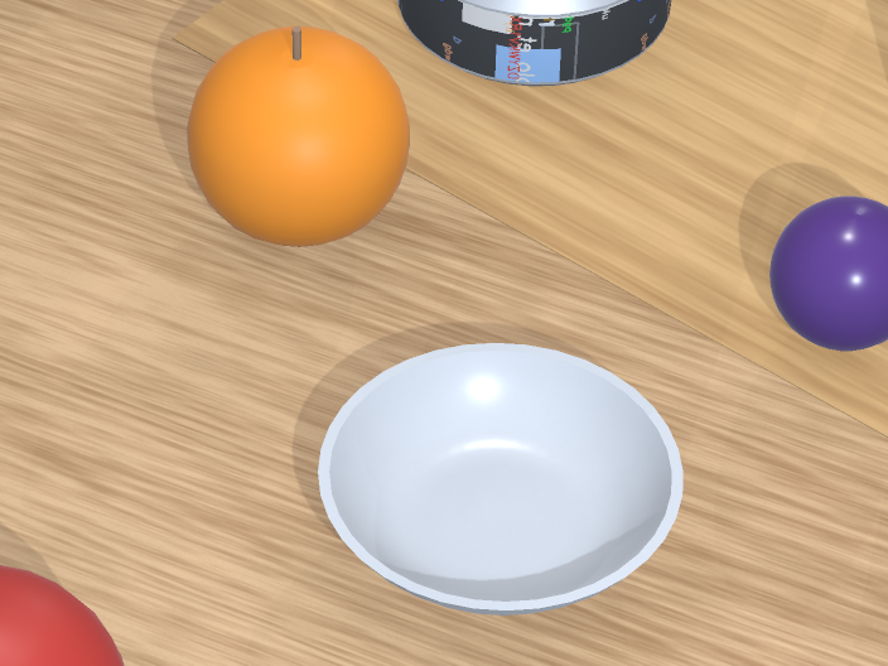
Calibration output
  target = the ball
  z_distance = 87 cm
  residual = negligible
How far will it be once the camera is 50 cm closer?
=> Going by the figure you gave, it's 37 cm.
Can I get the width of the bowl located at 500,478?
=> 9.3 cm wide.
